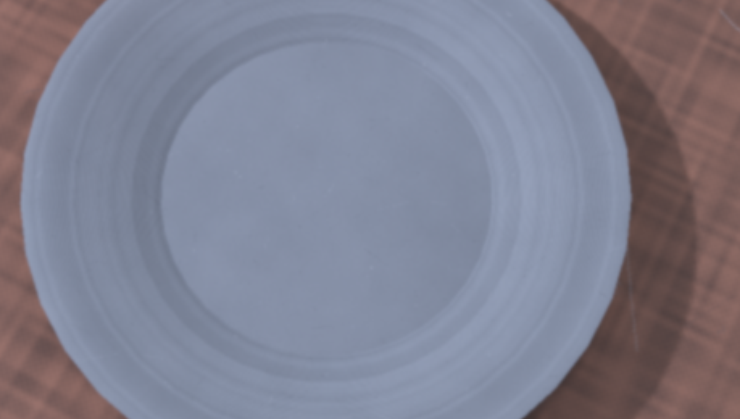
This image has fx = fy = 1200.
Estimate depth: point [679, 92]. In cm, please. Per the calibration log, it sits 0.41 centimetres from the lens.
I think there's been a mix-up: it looks like 37.4 centimetres, not 0.41 centimetres.
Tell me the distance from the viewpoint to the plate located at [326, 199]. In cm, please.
35.7 centimetres
